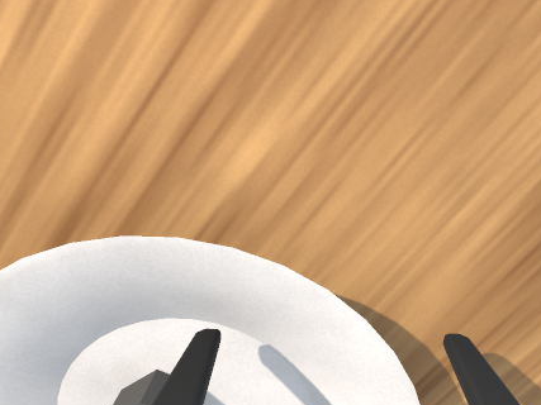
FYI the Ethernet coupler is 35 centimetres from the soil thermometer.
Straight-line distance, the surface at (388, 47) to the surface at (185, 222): 7.4 centimetres.
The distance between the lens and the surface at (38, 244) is 12.9 centimetres.
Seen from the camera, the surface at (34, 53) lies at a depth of 11 centimetres.
